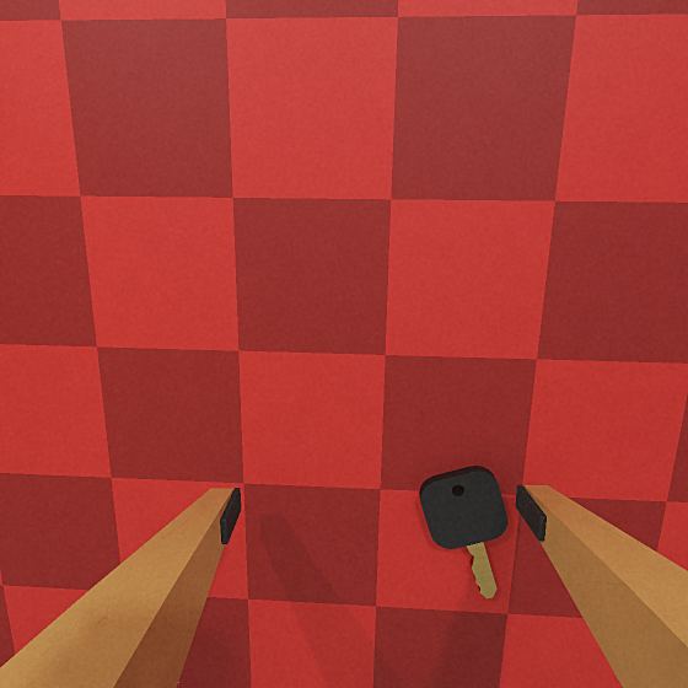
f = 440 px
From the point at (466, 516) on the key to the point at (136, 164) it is 14.9 cm.
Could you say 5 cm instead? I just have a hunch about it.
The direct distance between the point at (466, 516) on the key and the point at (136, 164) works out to 14.9 cm.
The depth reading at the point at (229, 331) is 13.8 cm.
